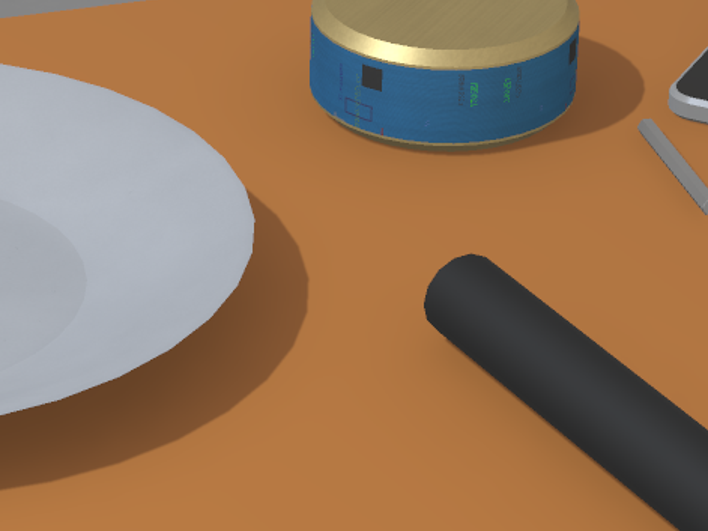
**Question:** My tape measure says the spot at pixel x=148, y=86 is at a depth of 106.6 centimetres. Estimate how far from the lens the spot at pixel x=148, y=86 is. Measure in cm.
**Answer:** 106.6 centimetres.

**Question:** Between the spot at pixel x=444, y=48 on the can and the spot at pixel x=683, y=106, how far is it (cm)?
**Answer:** Approximately 8 centimetres.

